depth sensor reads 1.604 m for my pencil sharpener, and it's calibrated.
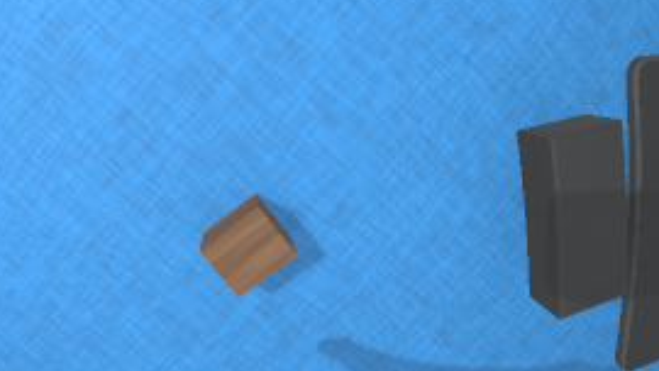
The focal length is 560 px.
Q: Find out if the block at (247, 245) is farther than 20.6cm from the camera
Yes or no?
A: no
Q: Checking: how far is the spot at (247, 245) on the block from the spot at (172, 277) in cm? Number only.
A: 3.9
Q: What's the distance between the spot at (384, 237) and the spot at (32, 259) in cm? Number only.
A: 13
